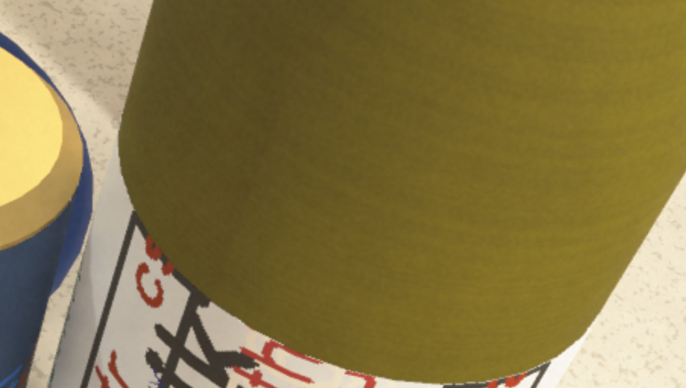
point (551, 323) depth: 21.1 cm.
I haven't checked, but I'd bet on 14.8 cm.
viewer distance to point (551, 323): 21.1 cm.
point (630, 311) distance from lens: 46.9 cm.
